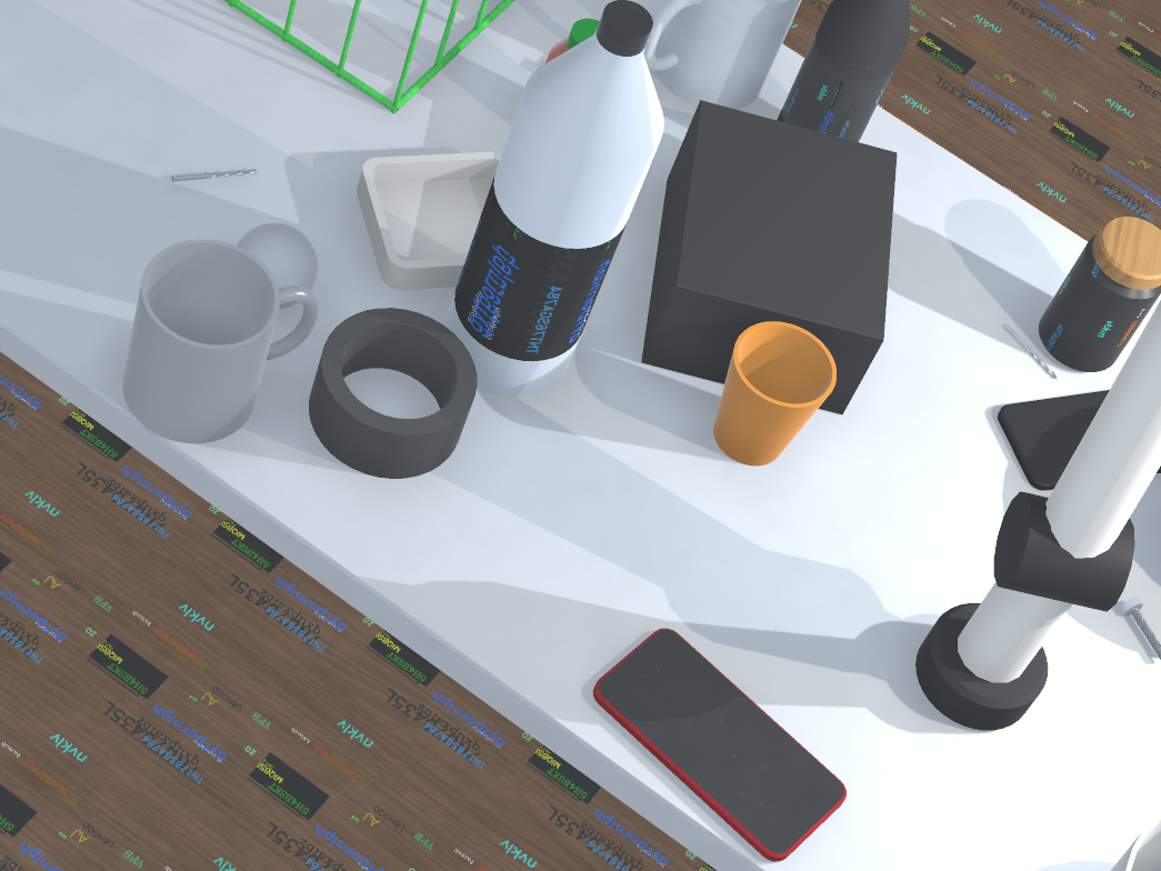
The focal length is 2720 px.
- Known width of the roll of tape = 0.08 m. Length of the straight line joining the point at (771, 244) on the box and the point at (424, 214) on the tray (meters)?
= 0.19
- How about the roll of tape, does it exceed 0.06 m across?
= Yes
